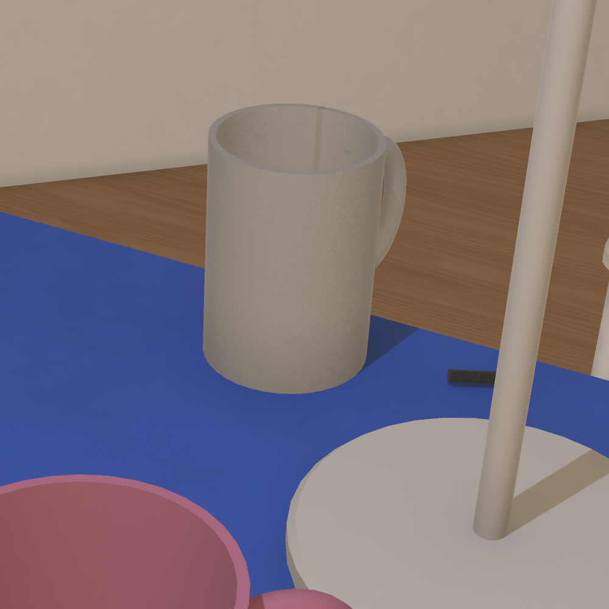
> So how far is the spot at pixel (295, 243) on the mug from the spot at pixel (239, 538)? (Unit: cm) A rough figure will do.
12
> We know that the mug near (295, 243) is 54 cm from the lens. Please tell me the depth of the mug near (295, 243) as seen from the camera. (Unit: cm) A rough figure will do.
54
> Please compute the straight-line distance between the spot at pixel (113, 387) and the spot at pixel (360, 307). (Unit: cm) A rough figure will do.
11
